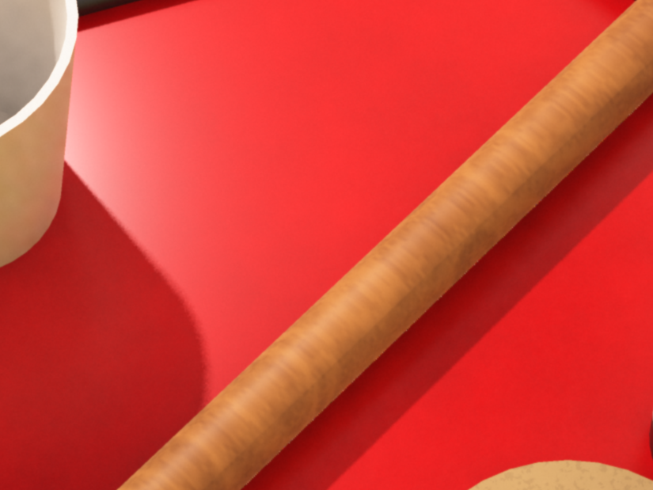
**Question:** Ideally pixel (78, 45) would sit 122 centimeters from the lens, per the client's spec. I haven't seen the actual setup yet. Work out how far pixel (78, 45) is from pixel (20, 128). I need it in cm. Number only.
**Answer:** 12.5

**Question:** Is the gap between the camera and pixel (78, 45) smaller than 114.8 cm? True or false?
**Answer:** true

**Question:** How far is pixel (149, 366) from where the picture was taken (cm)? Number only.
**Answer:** 85.7

